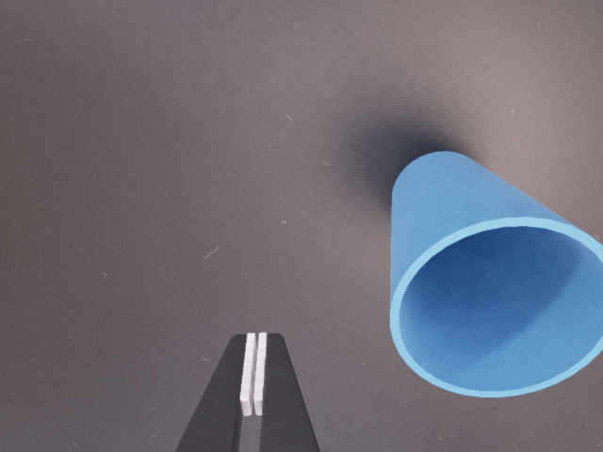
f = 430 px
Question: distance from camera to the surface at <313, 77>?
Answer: Around 8.6 inches.

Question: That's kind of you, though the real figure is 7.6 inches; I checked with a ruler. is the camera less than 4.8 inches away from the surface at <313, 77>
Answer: No.

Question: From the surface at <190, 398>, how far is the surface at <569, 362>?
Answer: Around 9.2 inches.

